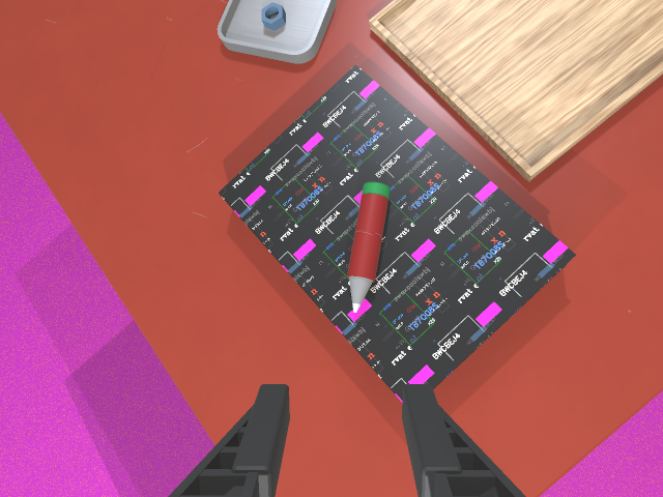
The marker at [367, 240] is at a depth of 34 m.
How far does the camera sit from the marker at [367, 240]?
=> It looks closer to 34.1 centimeters, so I'd double-check that 34 m.
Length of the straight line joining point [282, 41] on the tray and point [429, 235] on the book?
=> Looks like 22.9 centimeters.
